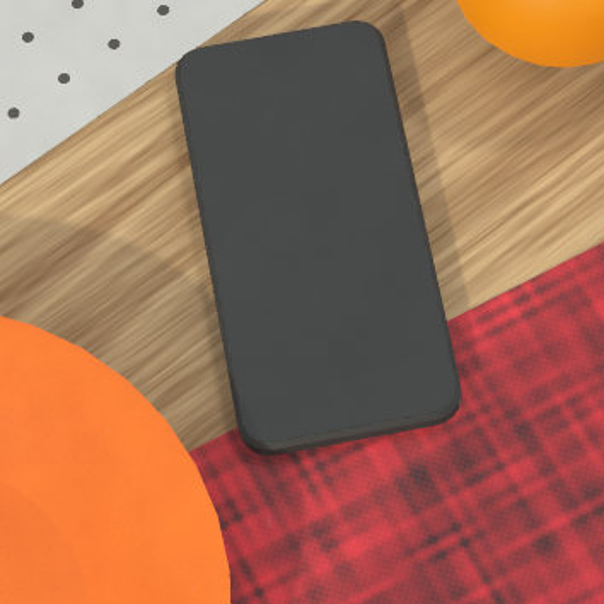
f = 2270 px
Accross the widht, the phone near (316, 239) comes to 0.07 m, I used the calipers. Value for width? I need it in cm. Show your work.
Physical size = 7.0 cm (your figure)
So the width is 7.0 cm.
